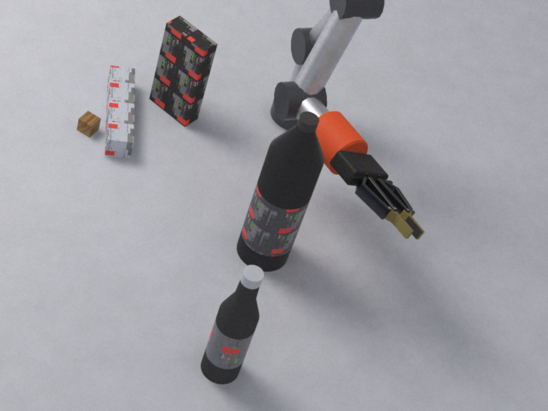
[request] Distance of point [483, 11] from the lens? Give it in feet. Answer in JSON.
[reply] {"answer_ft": 9}
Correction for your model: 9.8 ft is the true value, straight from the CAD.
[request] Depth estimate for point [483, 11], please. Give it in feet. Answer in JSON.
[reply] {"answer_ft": 9.8}
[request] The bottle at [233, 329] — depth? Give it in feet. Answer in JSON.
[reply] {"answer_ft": 6.6}
